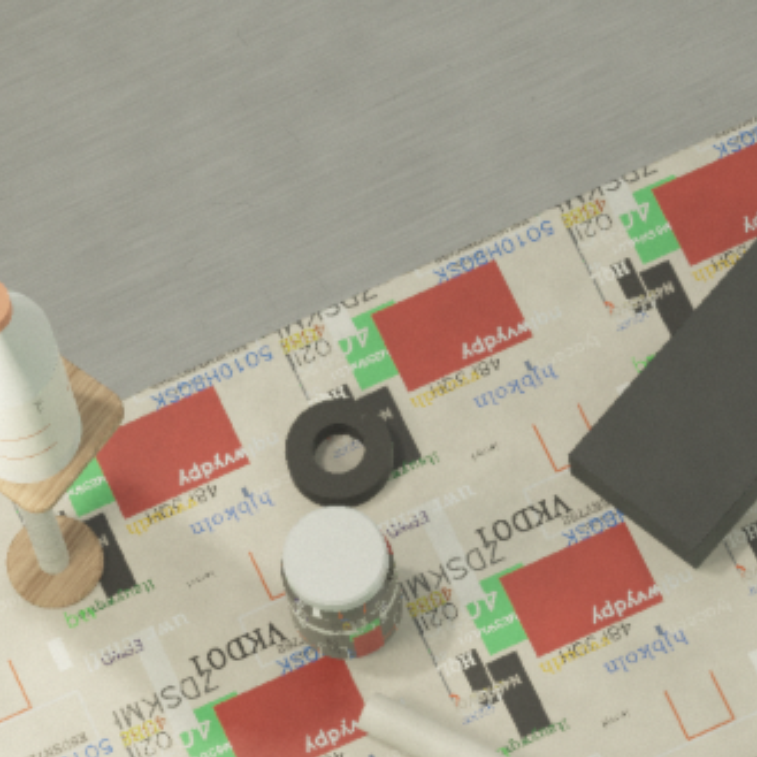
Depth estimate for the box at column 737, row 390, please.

13.7 ft

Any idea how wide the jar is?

0.2 ft

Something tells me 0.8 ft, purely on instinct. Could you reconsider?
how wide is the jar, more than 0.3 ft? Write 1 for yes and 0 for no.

0

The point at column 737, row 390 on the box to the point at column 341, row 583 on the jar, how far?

0.9 ft

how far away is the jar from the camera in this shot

13.4 ft

